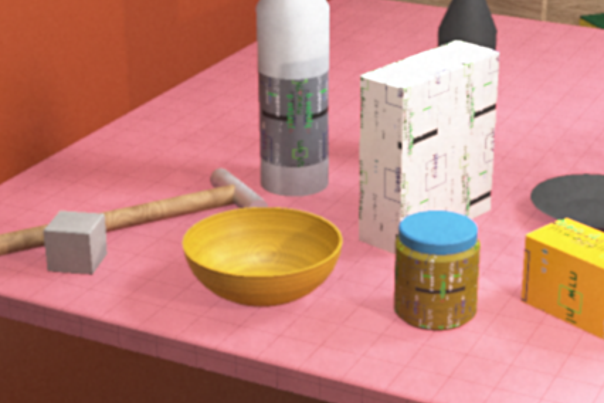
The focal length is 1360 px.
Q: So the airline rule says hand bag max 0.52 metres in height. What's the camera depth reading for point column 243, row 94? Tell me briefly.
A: 2.06 metres.
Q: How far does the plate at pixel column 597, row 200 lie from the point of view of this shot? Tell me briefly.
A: It's 1.68 metres away.
